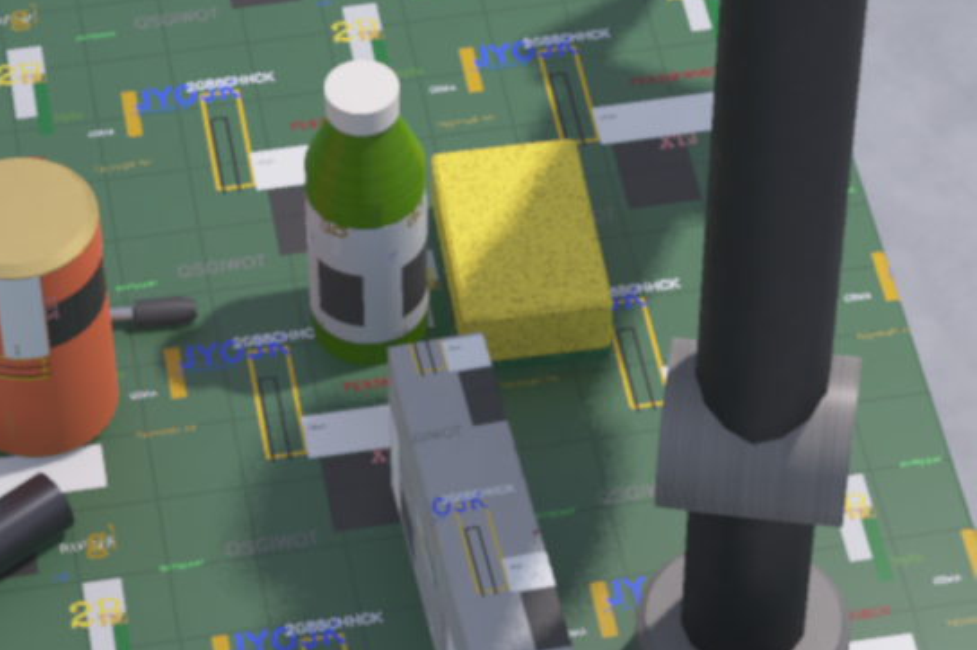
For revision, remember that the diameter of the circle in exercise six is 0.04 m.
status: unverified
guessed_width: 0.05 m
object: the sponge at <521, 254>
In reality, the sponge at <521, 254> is 0.07 m wide.
